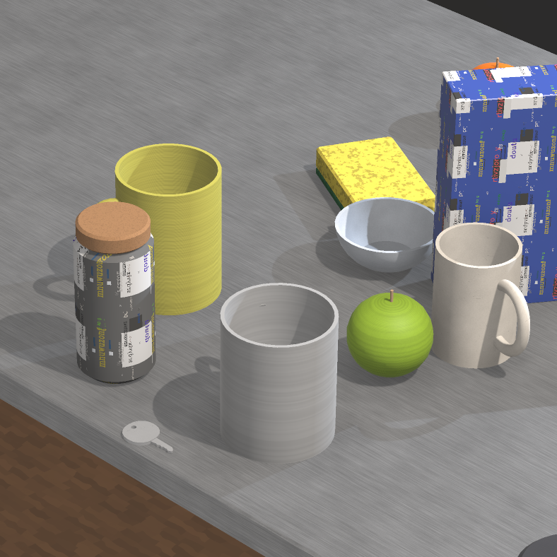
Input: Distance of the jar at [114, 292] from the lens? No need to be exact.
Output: 6 feet
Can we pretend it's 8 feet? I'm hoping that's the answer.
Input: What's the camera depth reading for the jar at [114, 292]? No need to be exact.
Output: 6 feet
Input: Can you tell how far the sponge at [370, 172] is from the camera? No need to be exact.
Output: 7 feet
